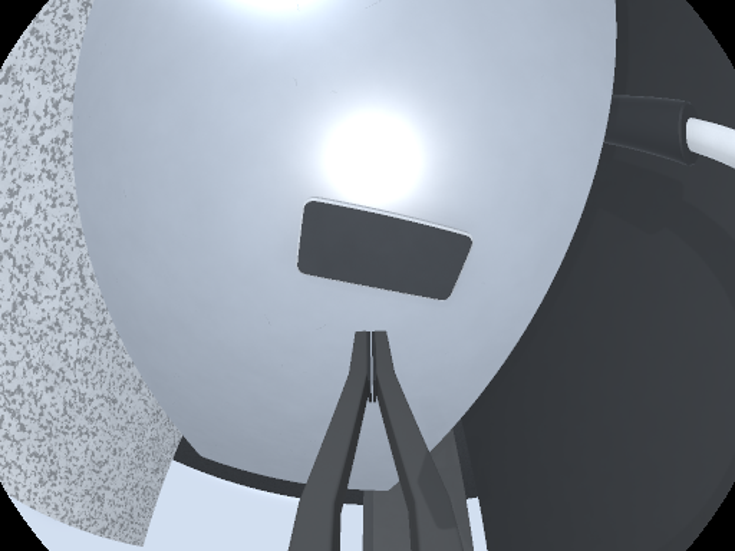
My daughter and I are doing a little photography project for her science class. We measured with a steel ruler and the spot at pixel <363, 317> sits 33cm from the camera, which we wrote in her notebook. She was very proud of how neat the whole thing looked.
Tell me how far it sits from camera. 33cm from the camera.
